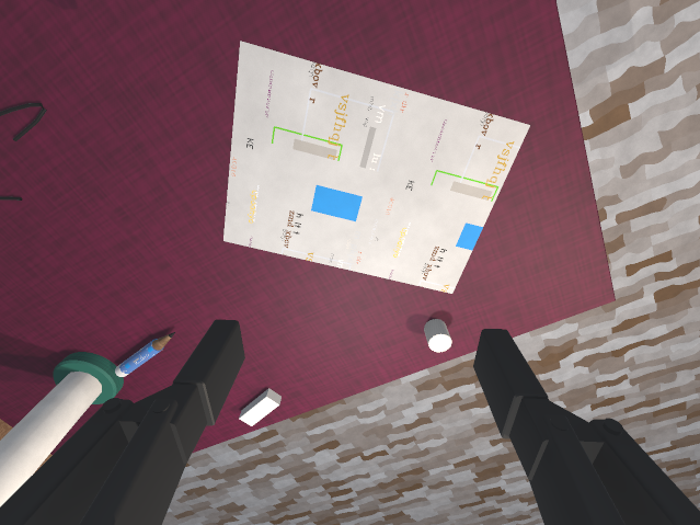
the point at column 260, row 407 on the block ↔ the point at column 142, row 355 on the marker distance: 18.3 centimeters.
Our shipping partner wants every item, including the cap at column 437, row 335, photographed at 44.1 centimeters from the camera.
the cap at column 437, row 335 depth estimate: 42.1 centimeters.
